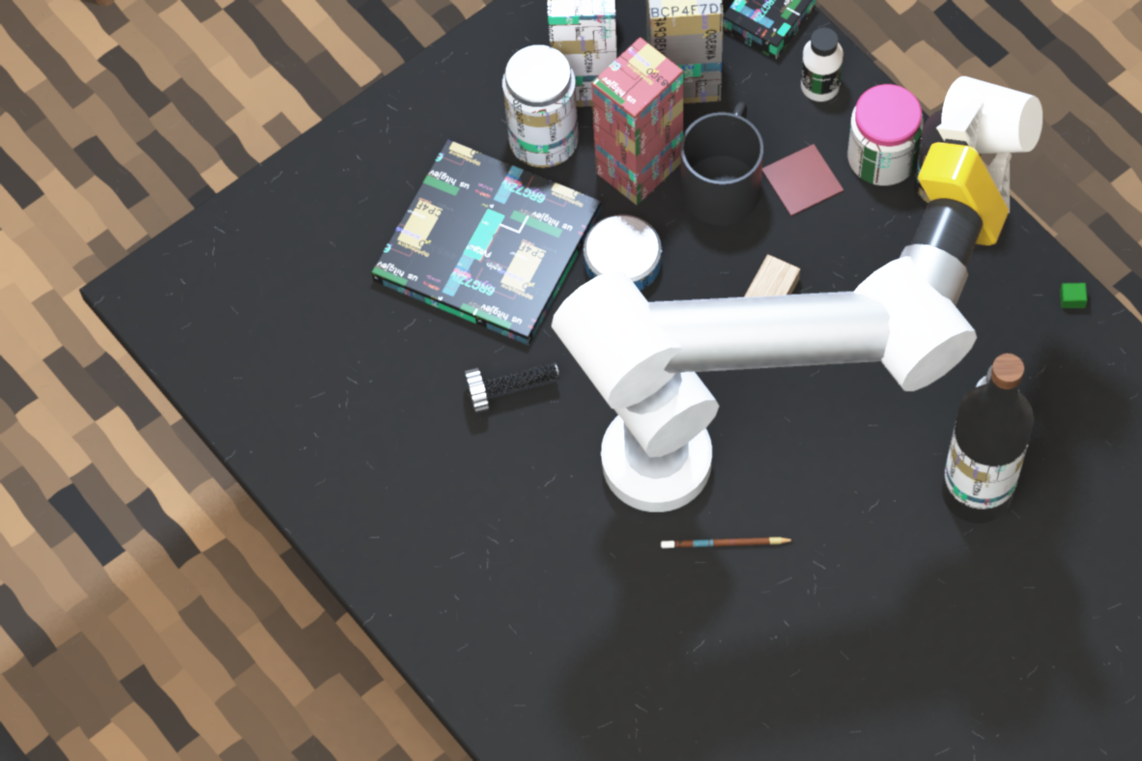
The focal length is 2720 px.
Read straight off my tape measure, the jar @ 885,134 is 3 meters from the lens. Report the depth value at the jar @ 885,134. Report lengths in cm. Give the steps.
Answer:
Distance ≈ 300.0 cm (your figure)
Answer: 300.0 cm
